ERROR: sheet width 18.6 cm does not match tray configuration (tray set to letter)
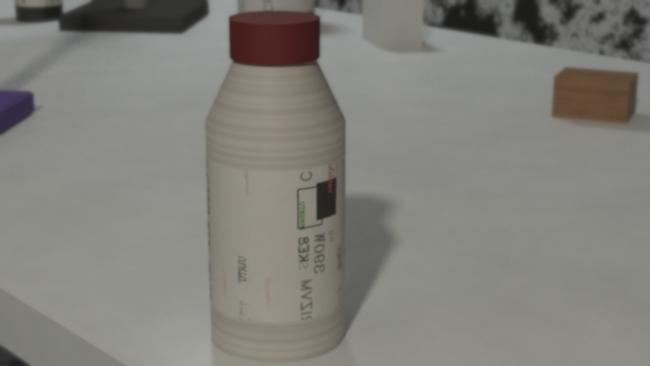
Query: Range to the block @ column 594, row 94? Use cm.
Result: 71.3
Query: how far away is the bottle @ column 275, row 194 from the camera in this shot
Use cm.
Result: 37
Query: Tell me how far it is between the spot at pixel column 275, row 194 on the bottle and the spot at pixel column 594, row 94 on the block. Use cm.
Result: 39.3
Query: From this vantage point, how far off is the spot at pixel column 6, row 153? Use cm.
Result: 64.2
